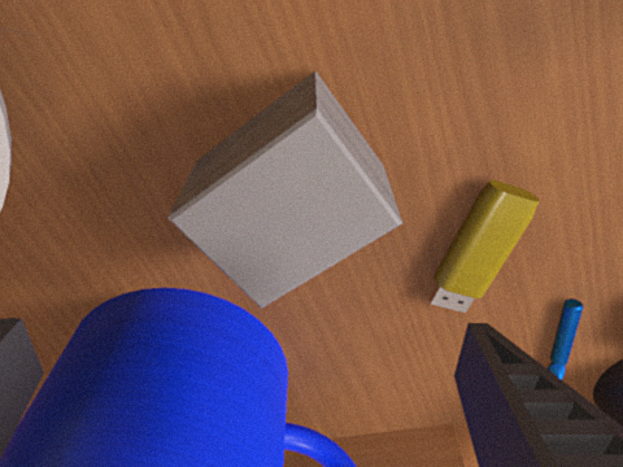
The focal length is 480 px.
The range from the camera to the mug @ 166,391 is 139 mm.
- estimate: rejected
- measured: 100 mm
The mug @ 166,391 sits 100 mm from the camera.
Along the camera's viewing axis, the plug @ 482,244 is 112 mm out.
